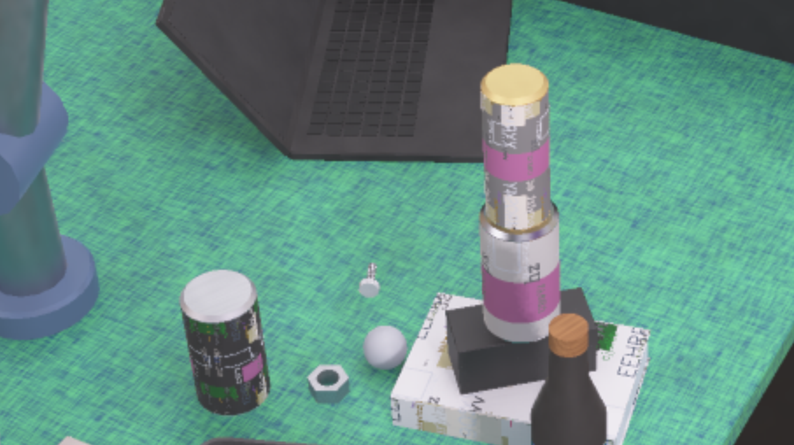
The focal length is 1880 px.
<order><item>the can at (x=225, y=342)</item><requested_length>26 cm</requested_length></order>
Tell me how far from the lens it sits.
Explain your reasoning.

True size: about 13.1 cm
Opposite edges: (213, 272), (239, 413)
Size in pixels = sqrt((239 - 213)^2 + (413 - 272)^2) = 143 px
Depth = focal length * true size / size in pixels = 1880 * 13.1 / 143 = 172.2 cm
